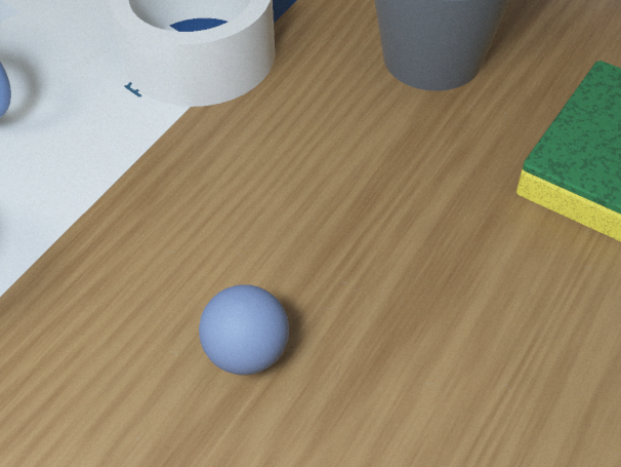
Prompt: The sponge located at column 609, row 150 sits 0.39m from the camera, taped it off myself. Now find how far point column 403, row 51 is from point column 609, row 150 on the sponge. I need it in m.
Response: I get 0.108m.

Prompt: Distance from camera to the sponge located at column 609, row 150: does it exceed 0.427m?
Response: Nope

